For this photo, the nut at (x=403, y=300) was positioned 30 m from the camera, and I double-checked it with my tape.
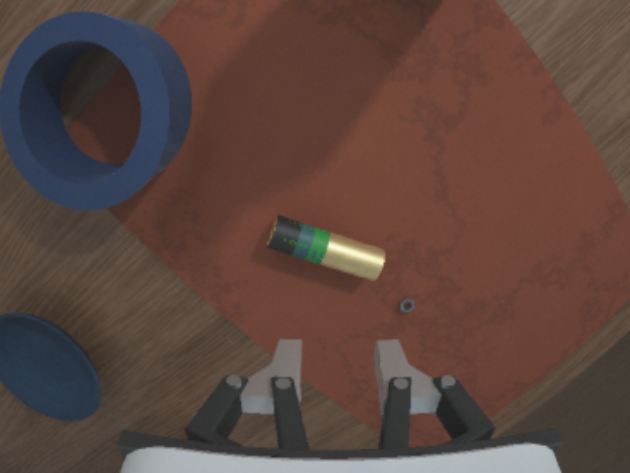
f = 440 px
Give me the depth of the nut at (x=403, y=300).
About 29.5 cm, going by the photo. Is 30 m a typo?
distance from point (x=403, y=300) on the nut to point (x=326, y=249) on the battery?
7.4 cm
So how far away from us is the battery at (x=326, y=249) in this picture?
26 cm
